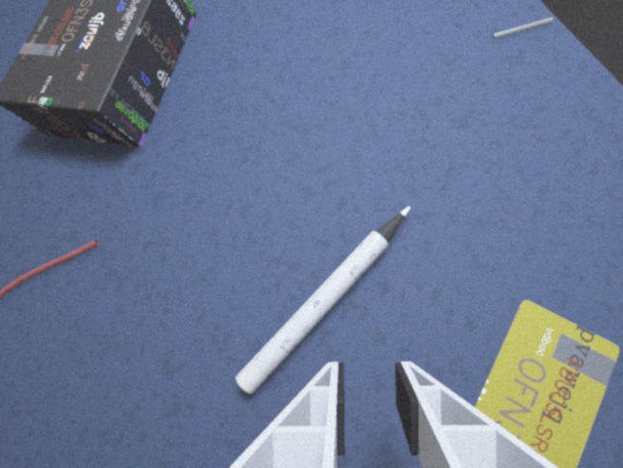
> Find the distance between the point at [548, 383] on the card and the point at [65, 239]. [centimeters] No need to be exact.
about 33 centimeters
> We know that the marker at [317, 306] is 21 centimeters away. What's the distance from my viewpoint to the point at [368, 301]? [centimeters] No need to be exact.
about 22 centimeters
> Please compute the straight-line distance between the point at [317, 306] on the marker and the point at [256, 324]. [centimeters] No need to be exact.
about 5 centimeters
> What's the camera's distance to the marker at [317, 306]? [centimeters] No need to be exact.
21 centimeters
